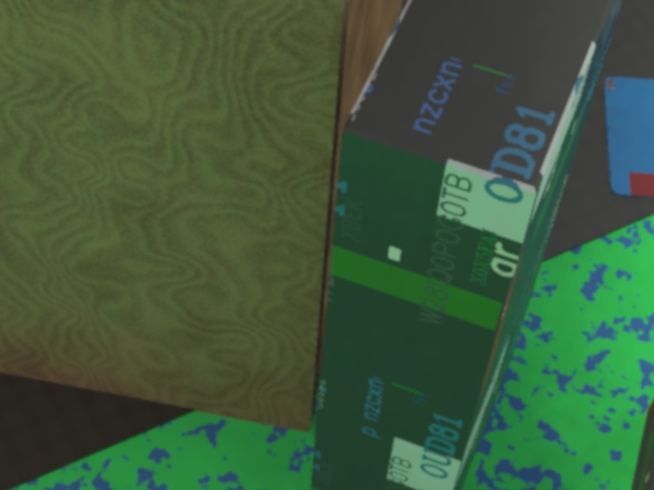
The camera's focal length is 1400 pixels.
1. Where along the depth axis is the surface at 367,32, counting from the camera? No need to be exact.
About 51 cm
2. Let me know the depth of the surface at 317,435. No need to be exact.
About 36 cm
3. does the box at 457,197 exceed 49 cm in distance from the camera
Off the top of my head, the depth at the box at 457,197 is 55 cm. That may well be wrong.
No
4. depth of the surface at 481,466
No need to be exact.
About 42 cm
